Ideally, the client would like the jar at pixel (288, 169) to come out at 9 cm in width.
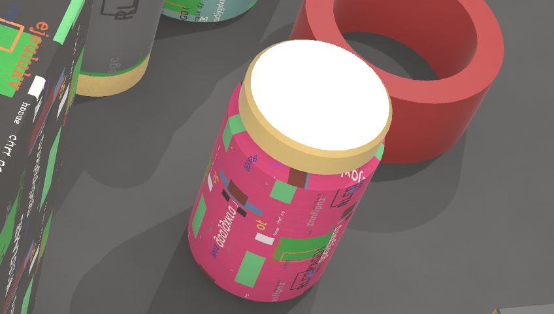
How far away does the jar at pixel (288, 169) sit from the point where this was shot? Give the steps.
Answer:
Actual size ≈ 6.4 cm
Edge pixels: (217, 136), (357, 205)
Apparent size = √((357 − 217)² + (205 − 136)²) = 156 px
Focal length ≈ 1260 px
Depth = focal length × actual size ÷ apparent size = 1260 × 6.4 ÷ 156 = 51.7 cm
